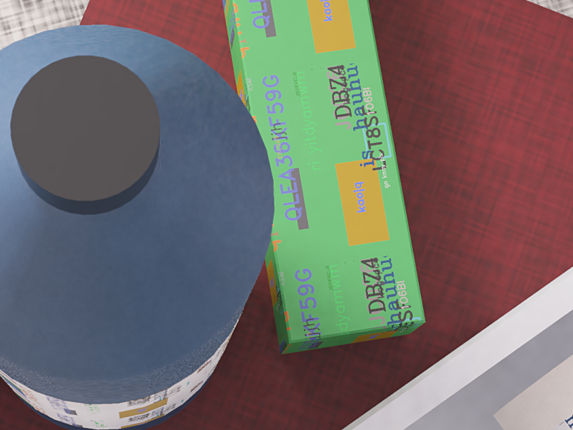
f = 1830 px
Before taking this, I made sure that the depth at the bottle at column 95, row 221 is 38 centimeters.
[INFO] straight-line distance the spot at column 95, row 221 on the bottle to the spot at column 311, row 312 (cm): 25.6
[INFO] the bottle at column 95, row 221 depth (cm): 38
